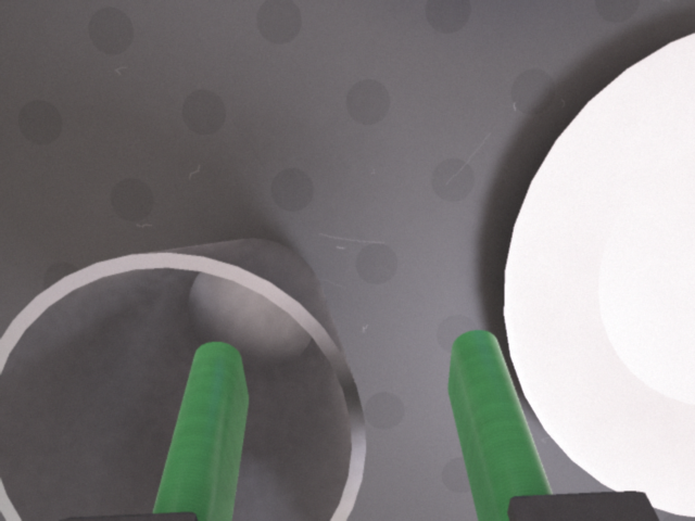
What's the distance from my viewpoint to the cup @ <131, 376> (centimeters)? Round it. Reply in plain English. 18 cm.
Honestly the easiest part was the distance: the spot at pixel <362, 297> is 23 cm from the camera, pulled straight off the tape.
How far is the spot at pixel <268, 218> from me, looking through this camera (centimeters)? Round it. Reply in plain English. It's 22 cm away.
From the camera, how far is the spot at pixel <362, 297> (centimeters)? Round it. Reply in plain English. Depth: 23 cm.
